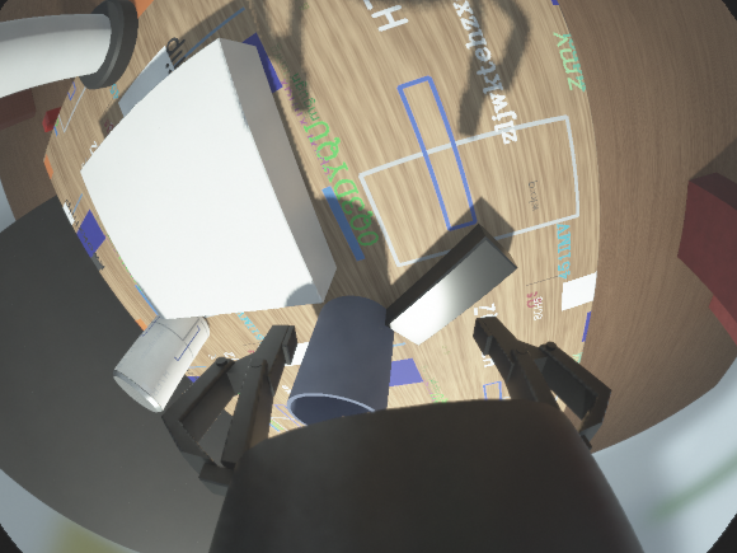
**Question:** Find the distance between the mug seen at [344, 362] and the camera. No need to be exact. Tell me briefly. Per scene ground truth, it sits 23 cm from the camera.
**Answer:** You said it's 23 cm.

